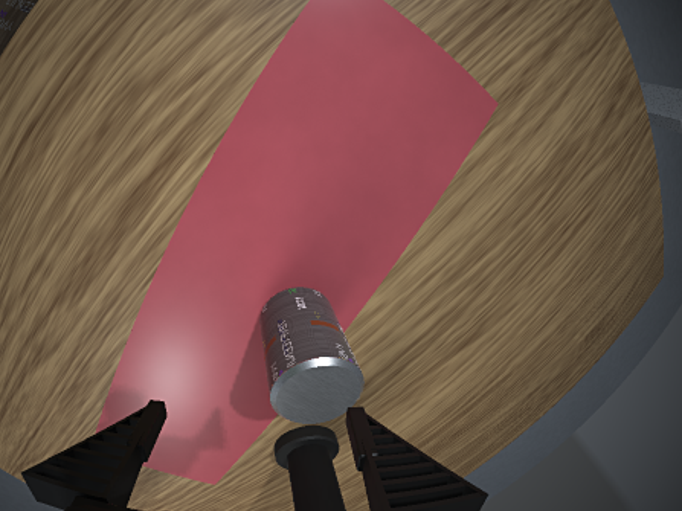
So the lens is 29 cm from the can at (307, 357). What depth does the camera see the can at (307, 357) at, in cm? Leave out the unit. 29
